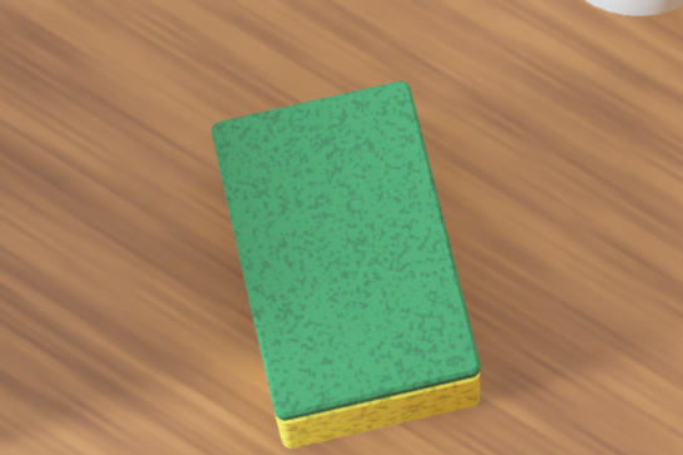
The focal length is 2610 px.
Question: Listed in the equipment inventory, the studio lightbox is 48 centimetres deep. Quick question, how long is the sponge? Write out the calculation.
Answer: Depth ≈ 75.6 cm
Edges: (311, 101), (386, 425)
Size in pixels = sqrt((386 - 311)^2 + (425 - 101)^2) = 333 px
True size = depth * size in pixels / focal length = 75.6 * 333 / 2610 = 9.6 cm
